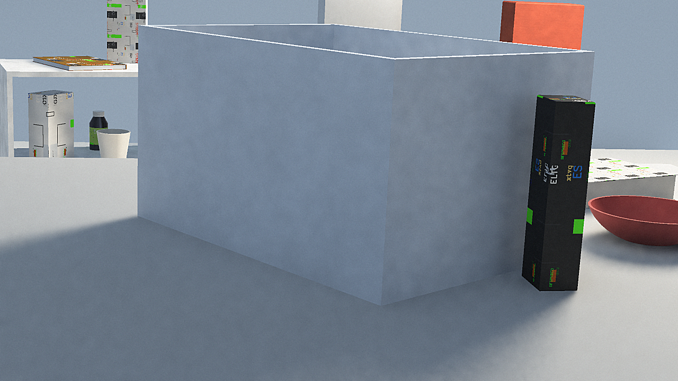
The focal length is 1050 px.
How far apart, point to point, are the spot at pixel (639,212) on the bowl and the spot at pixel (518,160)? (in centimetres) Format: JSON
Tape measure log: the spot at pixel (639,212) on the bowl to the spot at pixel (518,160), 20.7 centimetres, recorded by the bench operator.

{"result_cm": 20.7}

